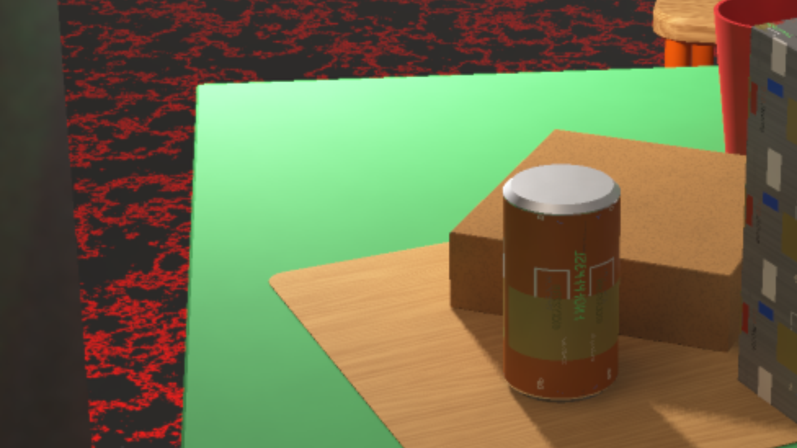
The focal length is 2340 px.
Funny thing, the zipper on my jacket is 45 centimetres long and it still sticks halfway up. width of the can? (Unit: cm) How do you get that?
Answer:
Distance ≈ 130.7 cm
Opposite edges: (503, 283), (618, 283)
Apparent span = 618 − 503 = 115 px
Physical span = distance × apparent span / focal length = 130.7 × 115 / 2340 = 6.4 cm
